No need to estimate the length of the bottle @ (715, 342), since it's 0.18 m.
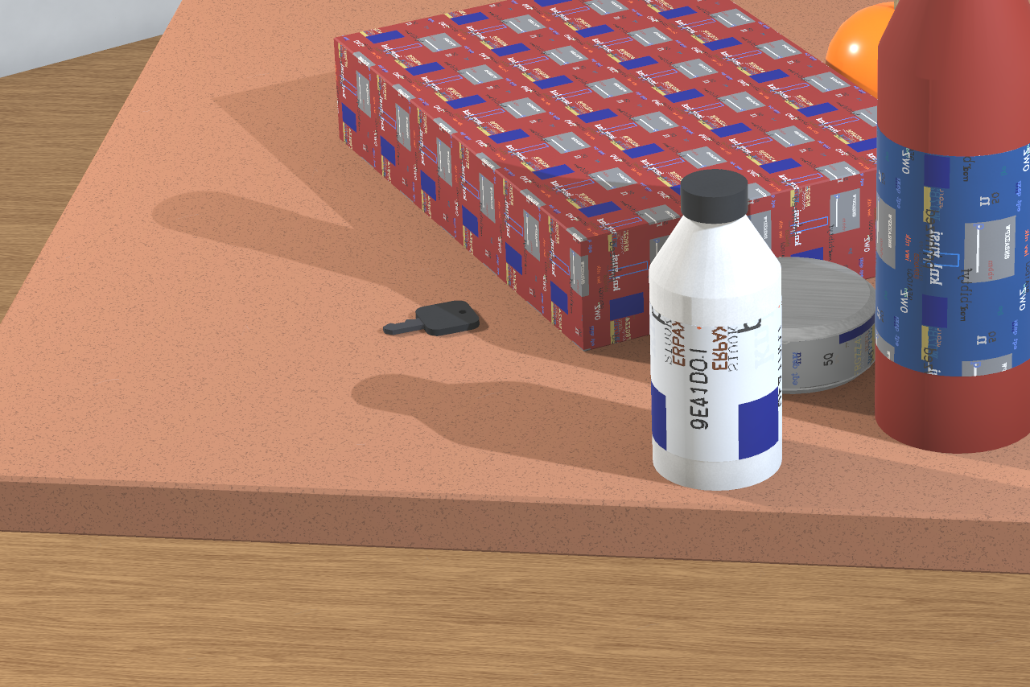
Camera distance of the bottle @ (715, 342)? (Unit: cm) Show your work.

Actual size ≈ 18.0 cm (your figure)
Edge pixels: (713, 169), (718, 490)
Apparent size = sqrt((718 - 713)^2 + (490 - 169)^2) = 321 px
Focal length ≈ 4000 px
Distance from the camera = focal length * actual size / apparent size = 4000 * 18.0 / 321 = 224.3 cm
